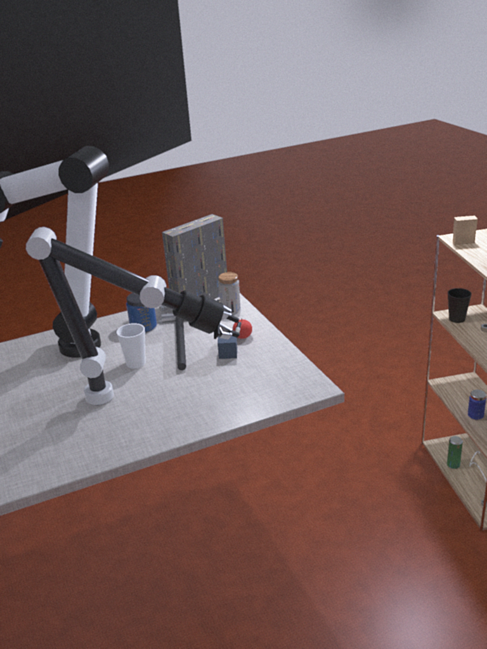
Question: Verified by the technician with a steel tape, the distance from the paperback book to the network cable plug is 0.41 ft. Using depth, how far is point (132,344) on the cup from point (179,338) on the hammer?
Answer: 0.6 ft

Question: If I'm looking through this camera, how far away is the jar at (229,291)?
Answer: 7.3 ft

